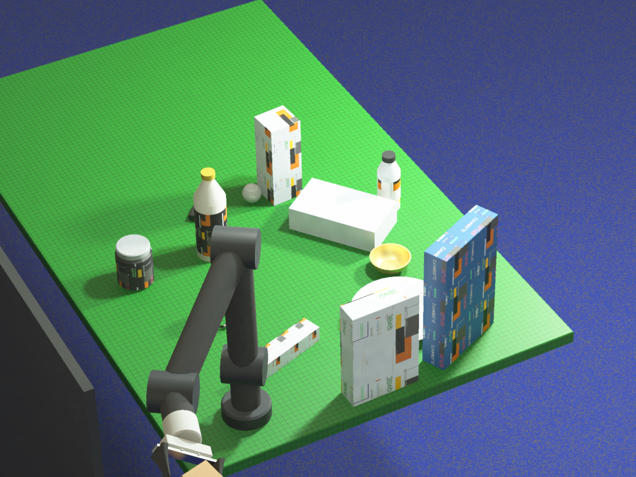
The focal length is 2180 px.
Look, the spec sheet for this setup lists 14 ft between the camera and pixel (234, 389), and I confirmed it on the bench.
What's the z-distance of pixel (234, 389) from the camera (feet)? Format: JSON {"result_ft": 14}
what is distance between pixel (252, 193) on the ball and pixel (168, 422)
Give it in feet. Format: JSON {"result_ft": 3.6}
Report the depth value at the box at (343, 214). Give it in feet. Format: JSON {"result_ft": 15.5}
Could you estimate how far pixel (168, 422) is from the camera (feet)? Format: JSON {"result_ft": 12.6}
